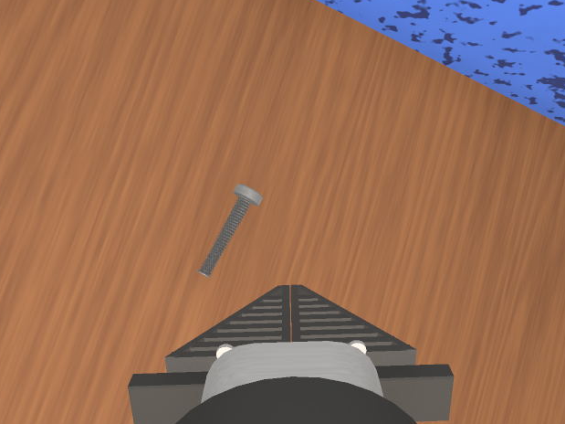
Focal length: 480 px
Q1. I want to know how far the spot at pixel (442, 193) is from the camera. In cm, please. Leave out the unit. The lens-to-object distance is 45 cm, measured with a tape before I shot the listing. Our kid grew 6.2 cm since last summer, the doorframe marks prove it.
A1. 45

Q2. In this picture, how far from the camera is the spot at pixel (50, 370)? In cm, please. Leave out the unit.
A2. 35.4

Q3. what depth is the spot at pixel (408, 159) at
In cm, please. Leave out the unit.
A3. 44

